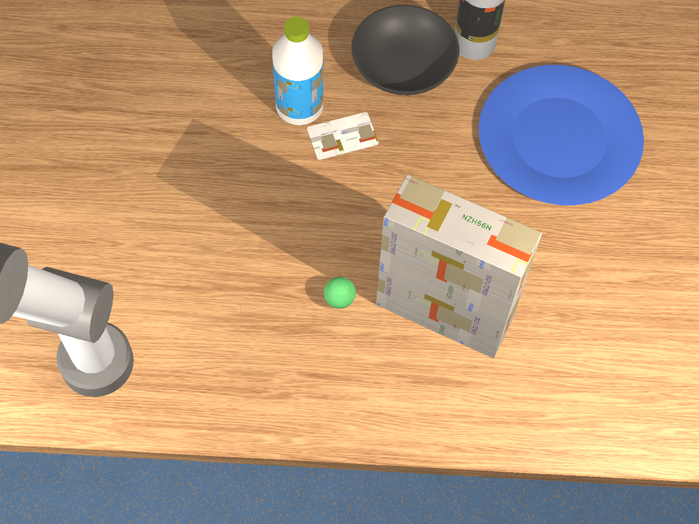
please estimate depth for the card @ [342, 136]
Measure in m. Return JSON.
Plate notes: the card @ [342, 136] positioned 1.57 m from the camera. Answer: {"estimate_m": 1.57}
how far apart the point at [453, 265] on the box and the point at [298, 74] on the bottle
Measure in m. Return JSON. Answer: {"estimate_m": 0.35}
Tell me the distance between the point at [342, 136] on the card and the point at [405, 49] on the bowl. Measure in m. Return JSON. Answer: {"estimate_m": 0.16}
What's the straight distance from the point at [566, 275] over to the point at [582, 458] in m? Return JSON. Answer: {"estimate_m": 0.23}
